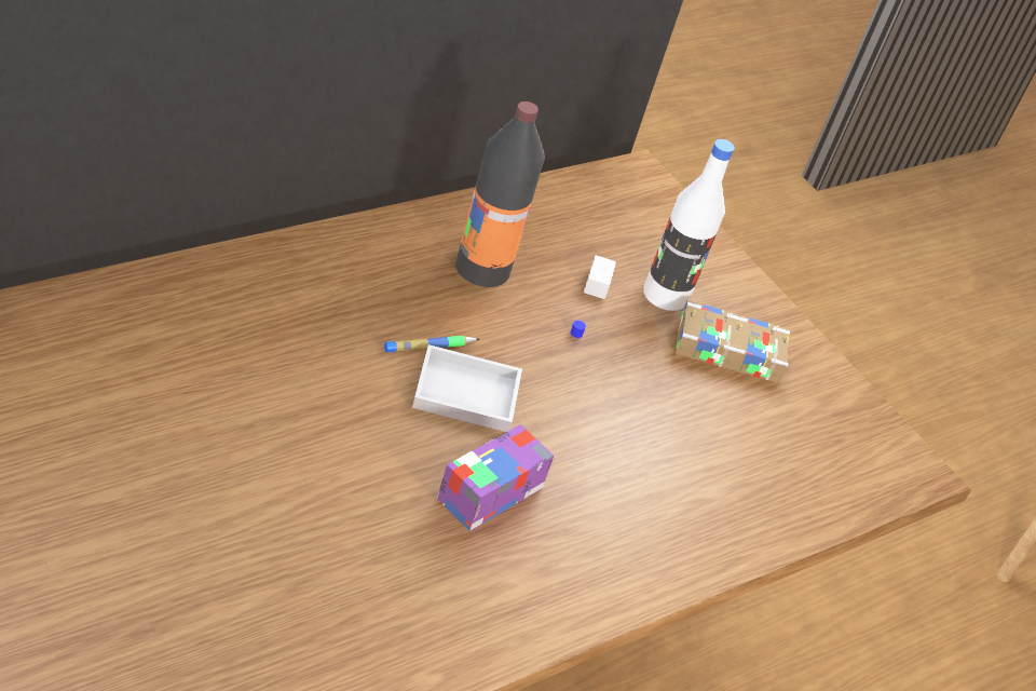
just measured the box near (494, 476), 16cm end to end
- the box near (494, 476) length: 16cm
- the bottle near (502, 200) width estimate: 9cm
